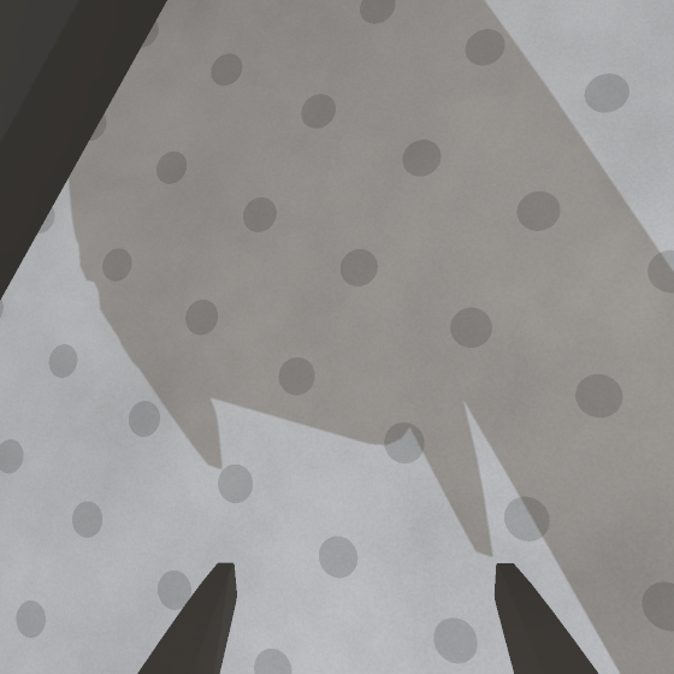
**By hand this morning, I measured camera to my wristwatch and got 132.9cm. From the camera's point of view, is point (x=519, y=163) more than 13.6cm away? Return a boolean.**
true

